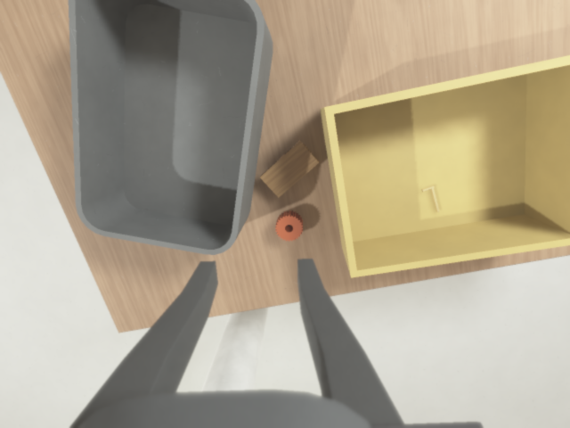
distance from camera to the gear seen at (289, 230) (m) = 0.363
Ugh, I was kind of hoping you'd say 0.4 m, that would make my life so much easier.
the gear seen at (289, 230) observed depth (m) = 0.363
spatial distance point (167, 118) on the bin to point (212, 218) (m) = 0.123
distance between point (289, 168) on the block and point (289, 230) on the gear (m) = 0.072
